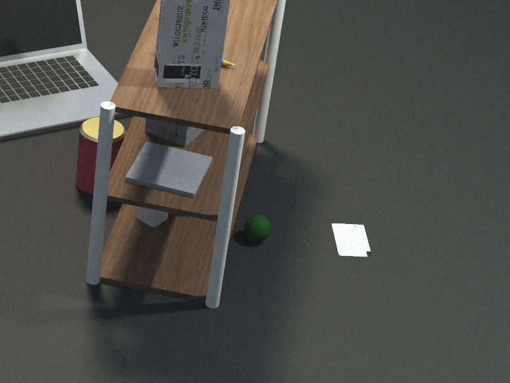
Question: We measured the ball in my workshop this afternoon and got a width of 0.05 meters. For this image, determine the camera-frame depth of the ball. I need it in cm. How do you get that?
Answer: Physical span = 5.0 cm (given)
Edges: (244, 228), (270, 228)
Span in the image = 270 - 244 = 26 px
Focal length ~ 1430 px
Distance from the camera = focal length * physical span / span in the image = 1430 * 5.0 / 26 = 275.0 cm
